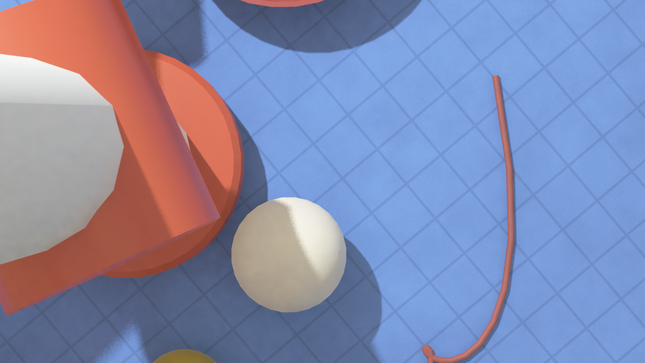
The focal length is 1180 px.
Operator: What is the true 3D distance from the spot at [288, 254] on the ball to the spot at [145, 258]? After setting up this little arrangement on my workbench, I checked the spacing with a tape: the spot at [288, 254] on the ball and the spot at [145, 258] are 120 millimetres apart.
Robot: 120 millimetres.
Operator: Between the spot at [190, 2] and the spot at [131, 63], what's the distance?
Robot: 304 millimetres.
